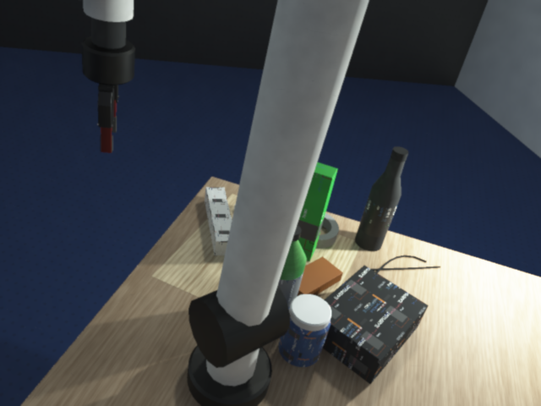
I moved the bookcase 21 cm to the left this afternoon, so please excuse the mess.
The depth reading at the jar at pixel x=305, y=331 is 72 cm.
